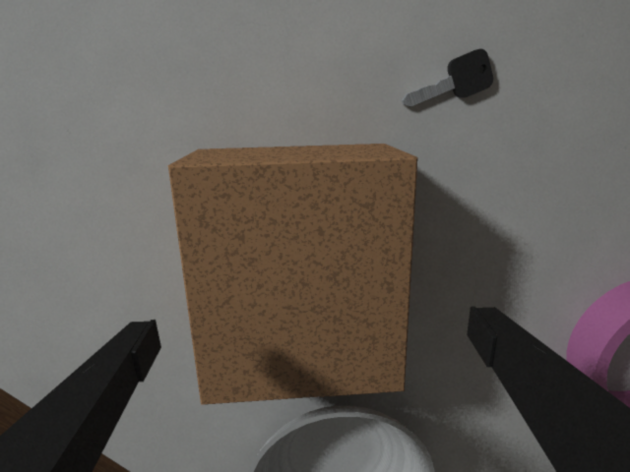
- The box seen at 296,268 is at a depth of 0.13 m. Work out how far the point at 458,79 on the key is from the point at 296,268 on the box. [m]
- 0.1 m
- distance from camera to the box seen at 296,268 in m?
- 0.13 m
